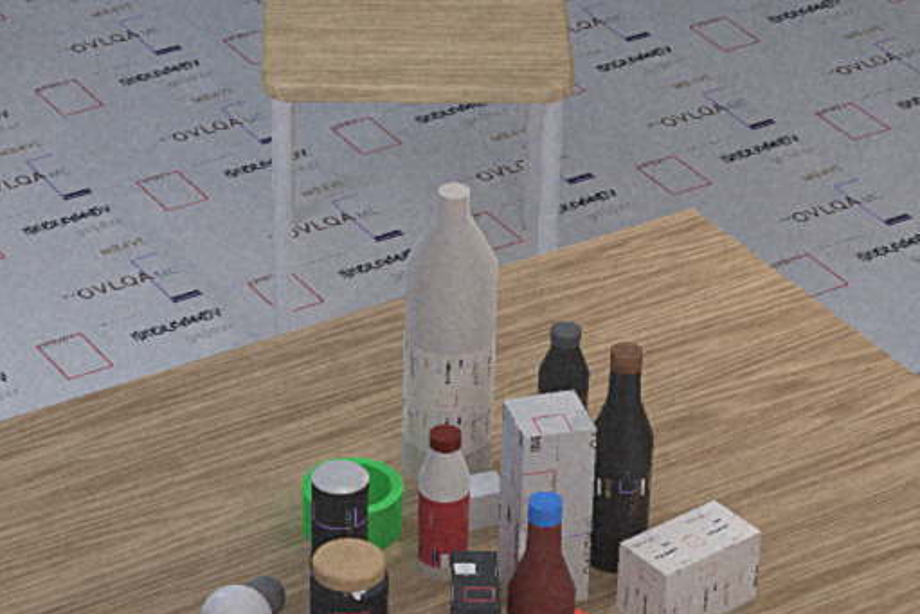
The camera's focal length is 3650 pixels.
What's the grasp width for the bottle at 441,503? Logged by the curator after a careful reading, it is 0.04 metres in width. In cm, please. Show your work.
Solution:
True size ≈ 4.0 cm, as given
There's nothing to calculate: the width is 4.0 cm.
